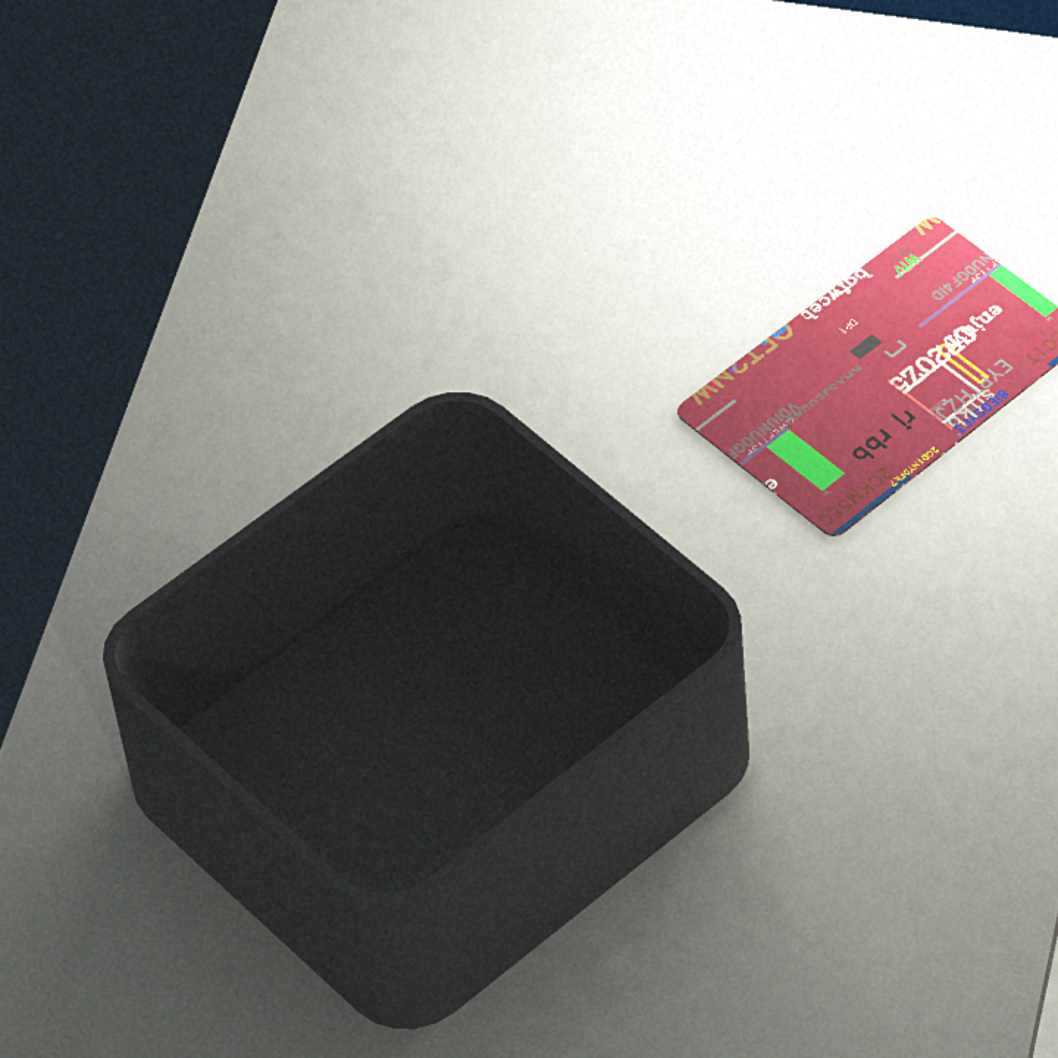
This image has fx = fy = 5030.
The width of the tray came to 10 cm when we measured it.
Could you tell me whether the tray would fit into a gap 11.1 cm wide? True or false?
True.
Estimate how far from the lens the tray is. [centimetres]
92.8 cm.
